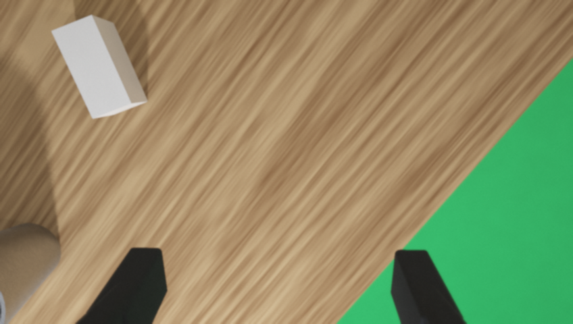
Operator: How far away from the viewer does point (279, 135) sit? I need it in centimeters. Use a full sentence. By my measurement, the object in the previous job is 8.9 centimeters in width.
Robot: The camera is separated from point (279, 135) by 37.1 centimeters.
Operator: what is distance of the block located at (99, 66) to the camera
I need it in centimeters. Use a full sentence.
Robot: Measured from the camera, the block located at (99, 66) is 31.6 centimeters away.
